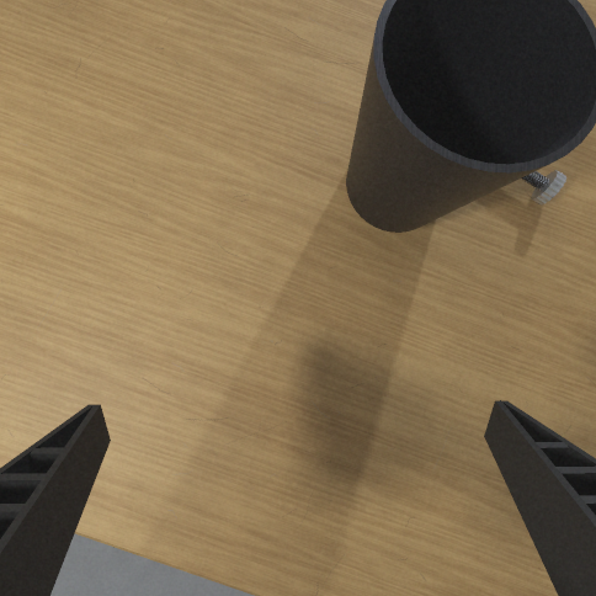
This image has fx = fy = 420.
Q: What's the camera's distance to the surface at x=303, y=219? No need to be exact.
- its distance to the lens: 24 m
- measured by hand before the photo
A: I think there's been a mix-up: it looks like 24 cm, not 24 m.
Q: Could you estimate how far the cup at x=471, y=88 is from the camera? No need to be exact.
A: 20 cm.
